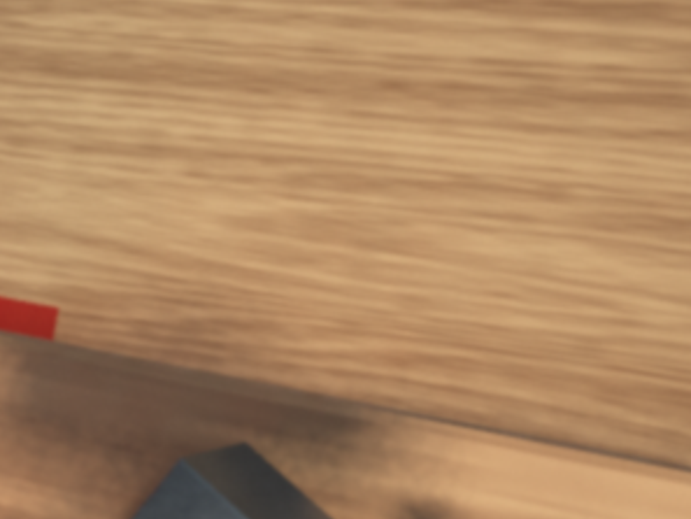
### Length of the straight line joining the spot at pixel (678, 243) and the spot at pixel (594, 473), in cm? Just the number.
85.7

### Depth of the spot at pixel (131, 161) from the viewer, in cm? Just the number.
105.9

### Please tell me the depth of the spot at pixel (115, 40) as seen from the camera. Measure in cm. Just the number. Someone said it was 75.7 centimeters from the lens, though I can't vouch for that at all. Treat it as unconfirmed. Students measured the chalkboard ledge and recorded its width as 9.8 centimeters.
108.4

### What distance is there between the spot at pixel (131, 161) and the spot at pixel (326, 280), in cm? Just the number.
28.4

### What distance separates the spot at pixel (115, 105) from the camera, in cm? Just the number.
107.2

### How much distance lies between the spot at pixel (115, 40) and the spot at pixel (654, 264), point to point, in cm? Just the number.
66.7

